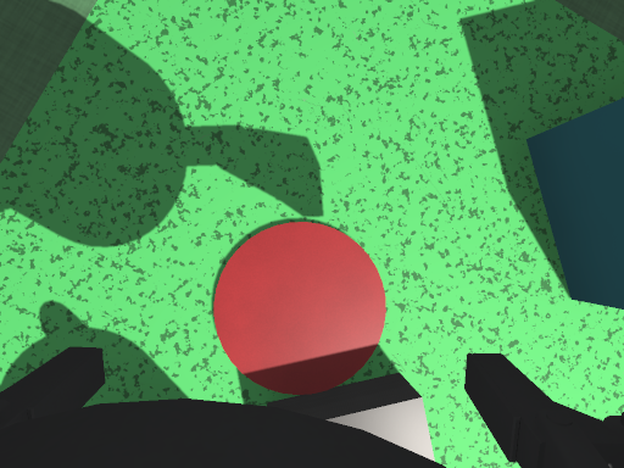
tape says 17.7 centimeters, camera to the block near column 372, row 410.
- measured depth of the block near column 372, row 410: 17.7 centimeters
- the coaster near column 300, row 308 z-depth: 20.6 centimeters
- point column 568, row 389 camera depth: 22 centimeters
